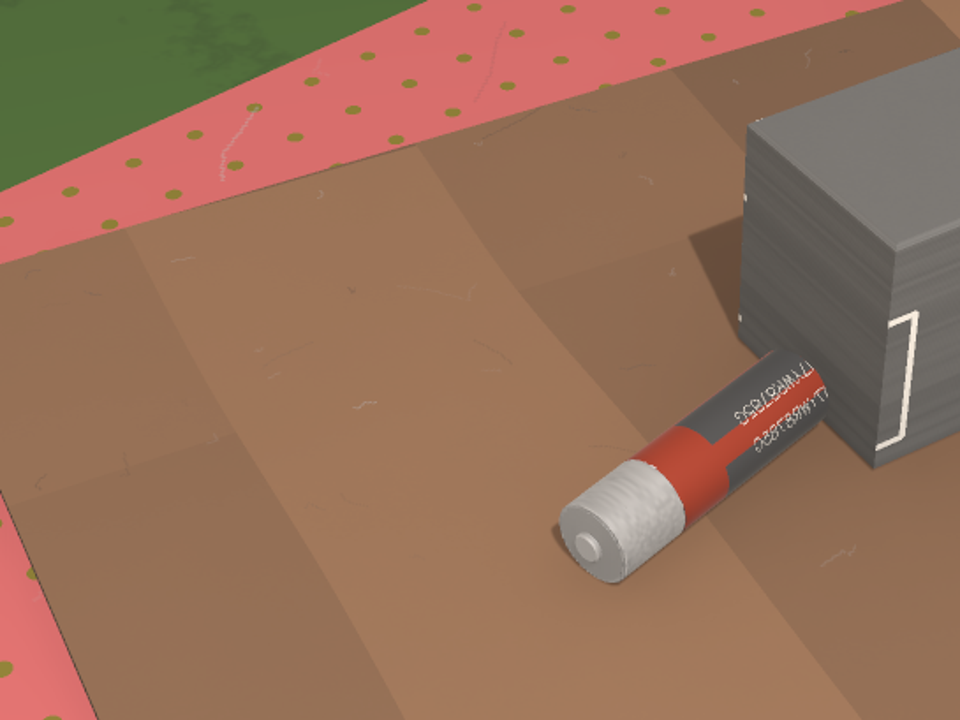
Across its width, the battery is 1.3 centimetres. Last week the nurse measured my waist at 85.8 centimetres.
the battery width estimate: 1.3 centimetres
